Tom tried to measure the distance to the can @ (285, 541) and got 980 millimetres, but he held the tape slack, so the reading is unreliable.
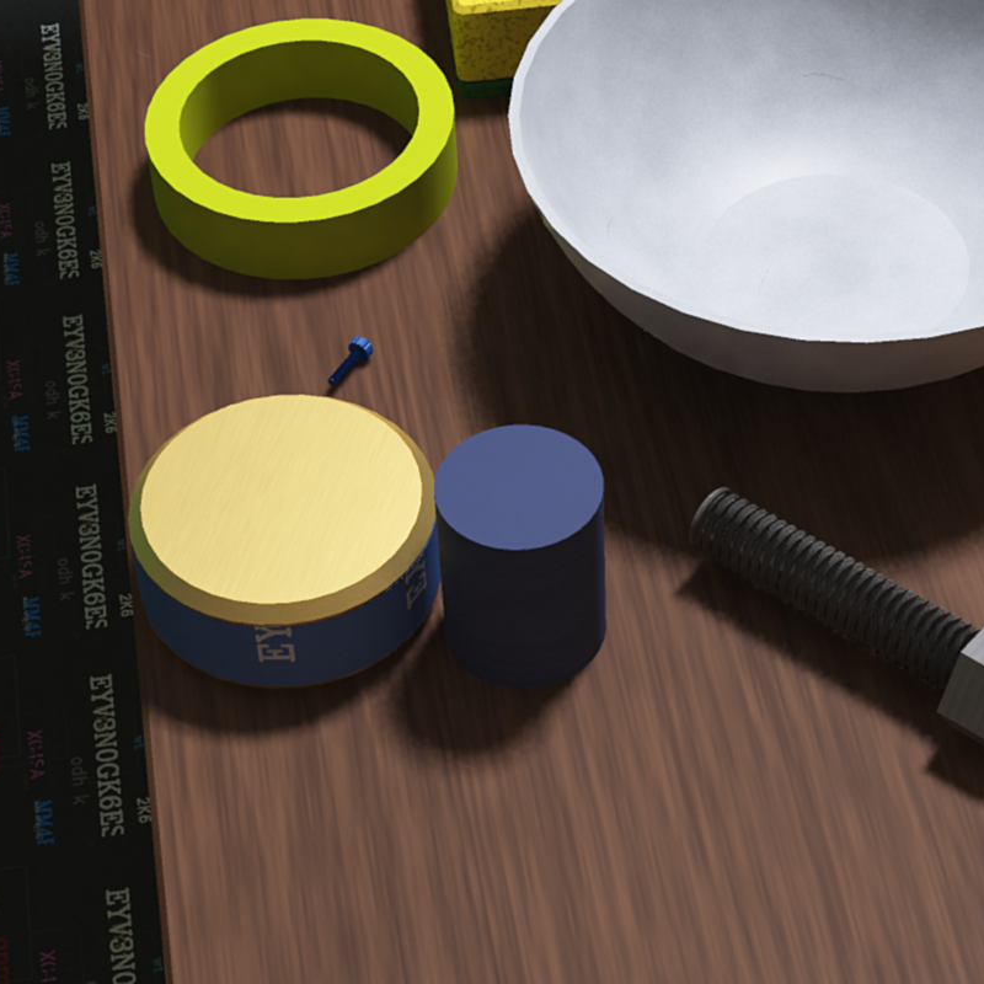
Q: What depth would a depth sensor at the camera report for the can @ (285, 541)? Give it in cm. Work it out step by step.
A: Actual size ≈ 8.2 cm
Opposite edges: (133, 553), (436, 531)
Apparent size = sqrt((436 - 133)^2 + (553 - 531)^2) = 304 px
Focal length ≈ 3030 px
Distance from the camera = focal length * actual size / apparent size = 3030 * 8.2 / 304 = 81.7 cm
